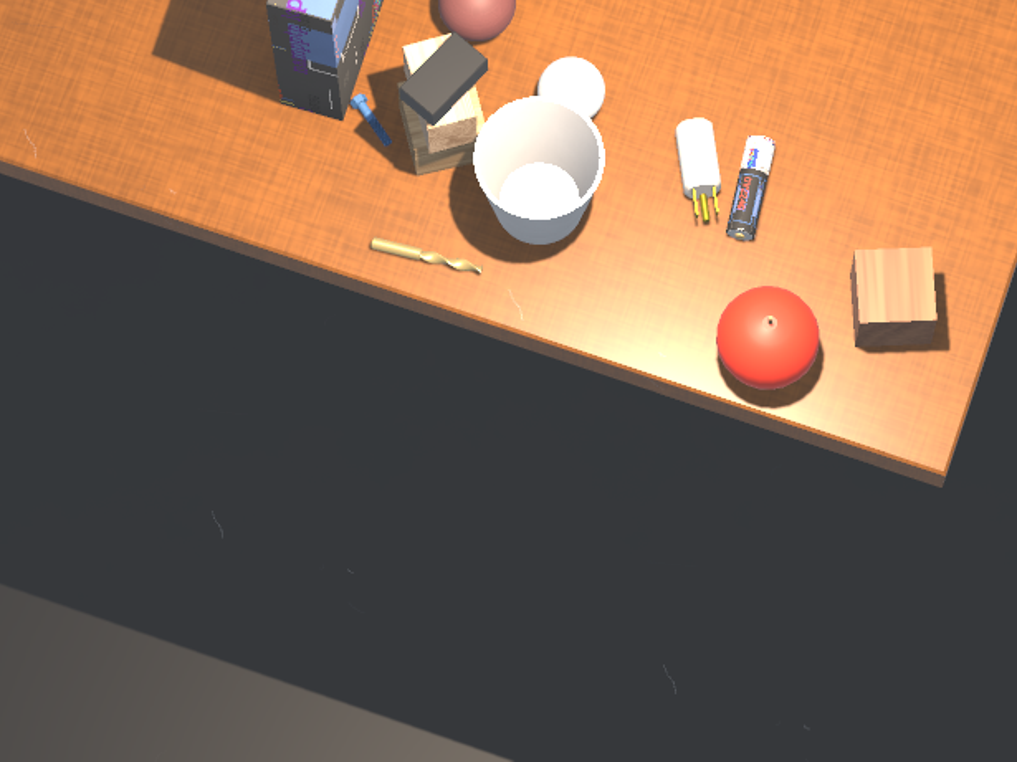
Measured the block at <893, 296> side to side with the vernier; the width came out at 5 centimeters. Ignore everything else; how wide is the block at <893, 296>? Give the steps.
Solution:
Actual span ≈ 5.0 cm (as stated)
No estimate is needed, so the answer is 5.0 cm.
